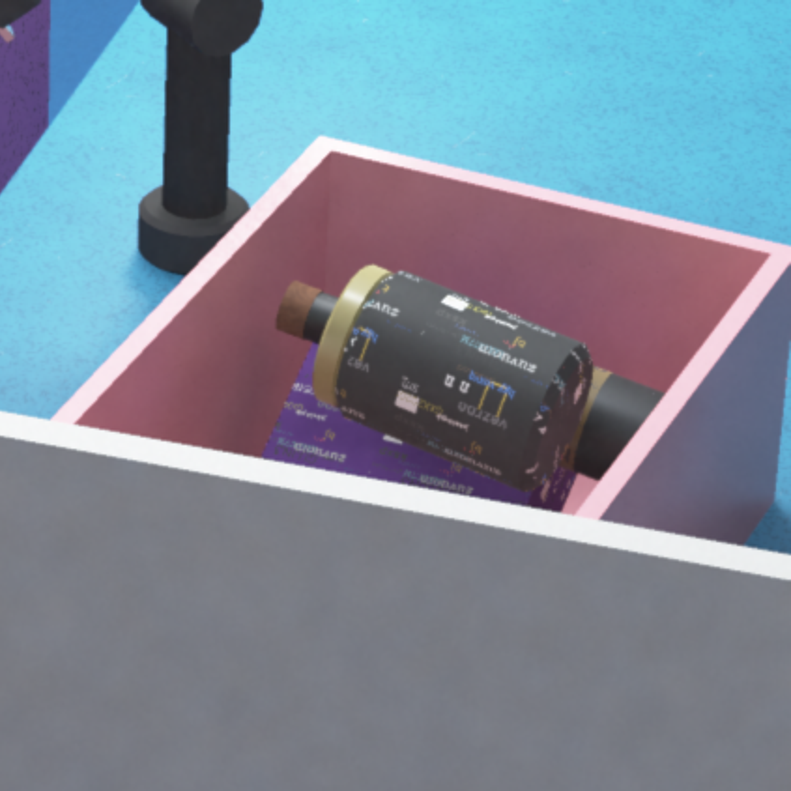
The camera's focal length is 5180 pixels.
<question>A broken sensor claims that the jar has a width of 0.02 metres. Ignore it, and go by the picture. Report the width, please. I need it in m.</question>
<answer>0.09</answer>
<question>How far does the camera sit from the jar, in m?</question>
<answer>2.82</answer>
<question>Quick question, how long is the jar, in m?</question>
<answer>0.15</answer>
